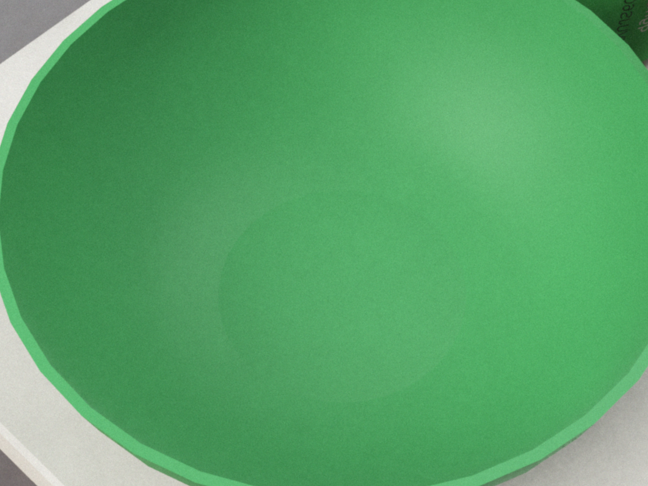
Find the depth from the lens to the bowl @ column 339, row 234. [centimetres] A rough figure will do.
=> Maybe 41 cm.
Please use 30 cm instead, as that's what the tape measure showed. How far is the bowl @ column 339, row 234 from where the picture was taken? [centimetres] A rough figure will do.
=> The answer is 30 cm.
